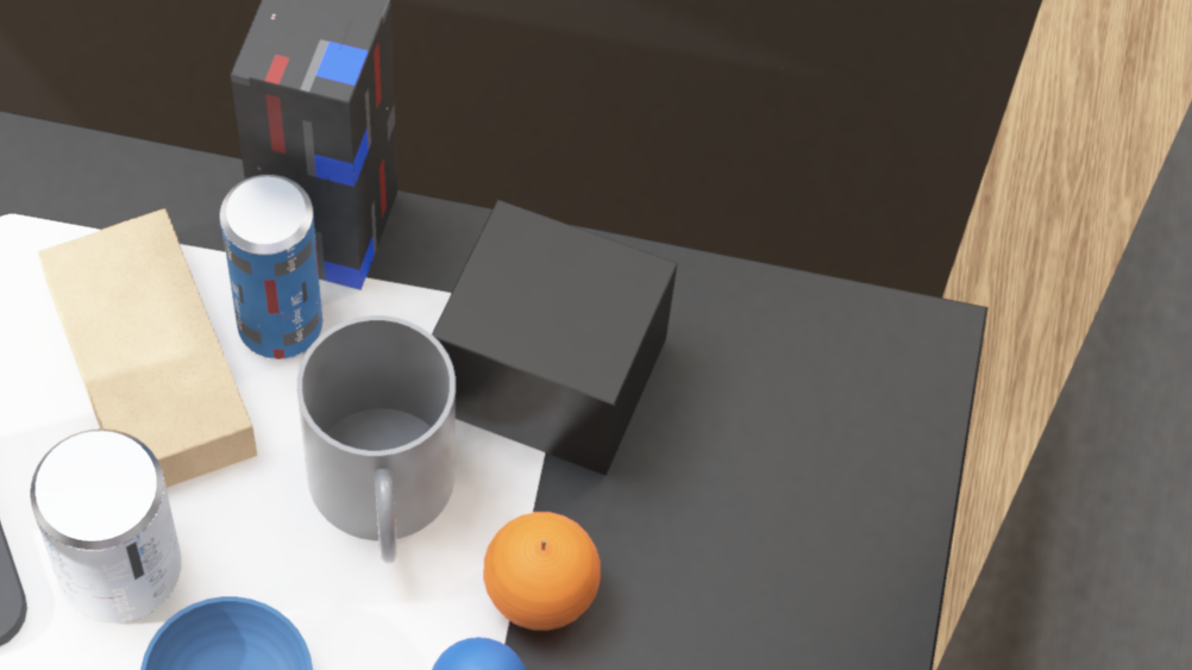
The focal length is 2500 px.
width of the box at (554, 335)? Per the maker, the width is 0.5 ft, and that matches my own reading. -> 0.5 ft
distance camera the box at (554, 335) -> 5.6 ft
